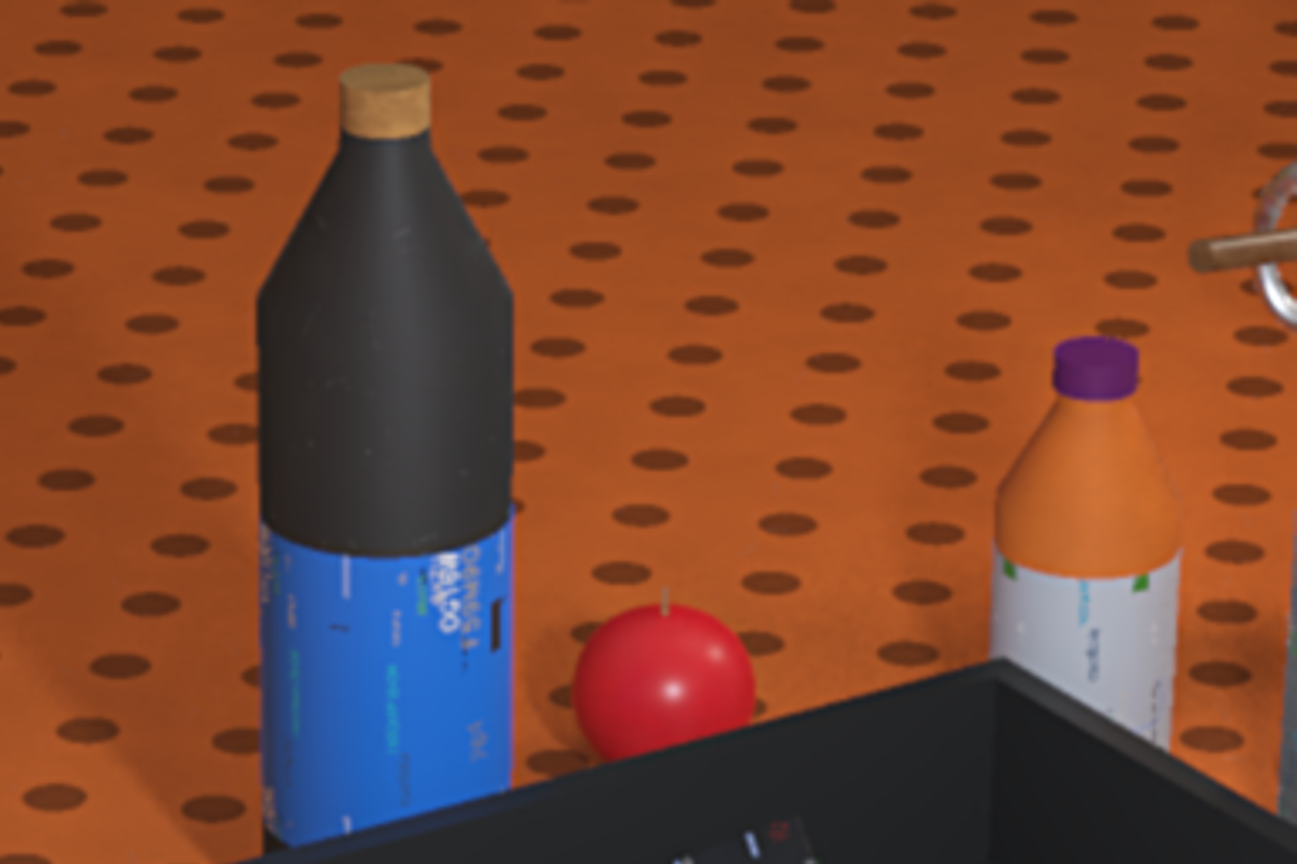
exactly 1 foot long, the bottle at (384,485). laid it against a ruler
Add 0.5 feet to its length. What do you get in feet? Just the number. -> 1.5
